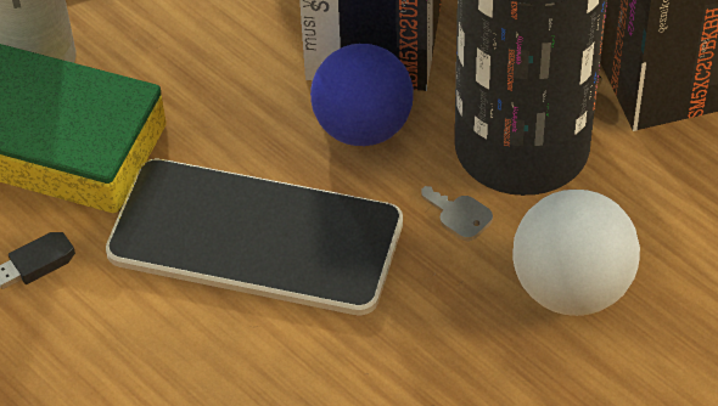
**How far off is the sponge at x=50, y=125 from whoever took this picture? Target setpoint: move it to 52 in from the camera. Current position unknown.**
About 40.9 in.

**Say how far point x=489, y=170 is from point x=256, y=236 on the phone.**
About 5.2 in.

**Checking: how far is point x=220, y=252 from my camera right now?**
About 39.9 in.

